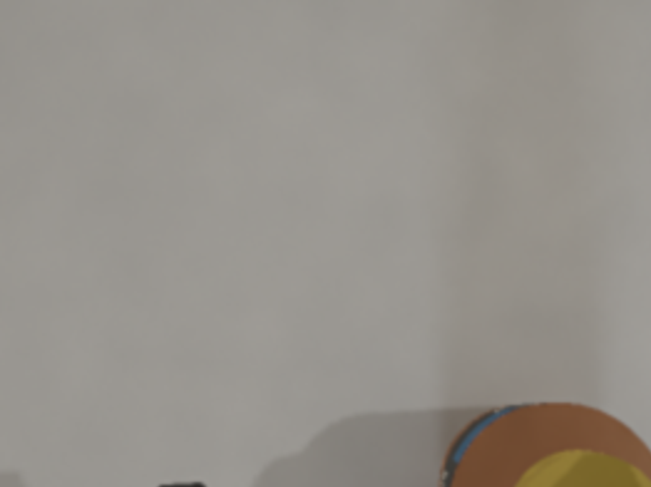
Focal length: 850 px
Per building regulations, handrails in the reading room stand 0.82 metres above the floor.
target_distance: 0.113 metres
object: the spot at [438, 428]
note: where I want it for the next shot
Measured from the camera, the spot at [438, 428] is 0.257 metres away.
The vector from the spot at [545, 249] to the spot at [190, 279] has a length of 0.113 metres.
